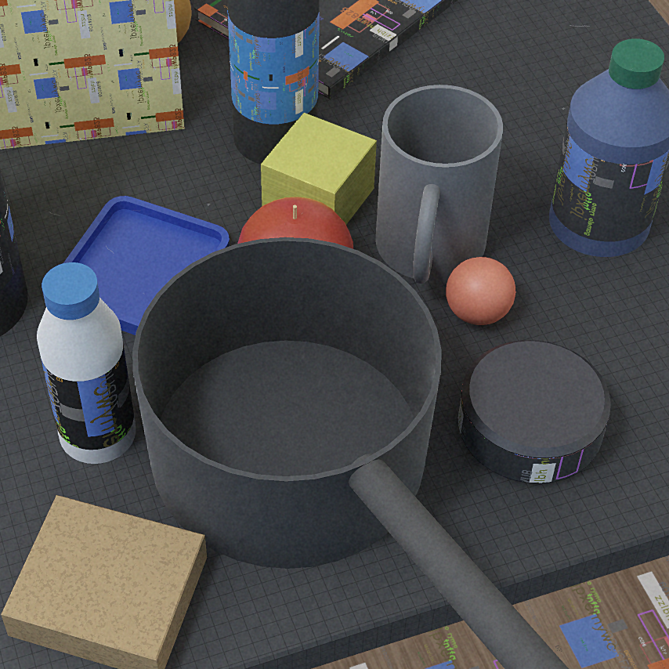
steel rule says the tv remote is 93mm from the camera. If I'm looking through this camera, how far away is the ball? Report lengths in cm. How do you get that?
Physical size ≈ 4.2 cm
Opposite edges: (446, 291), (515, 291)
Size in the image = 515 - 446 = 69 px
Focal length ≈ 1460 px
Distance from the camera = focal length * physical size / size in the image = 1460 * 4.2 / 69 = 88.9 cm
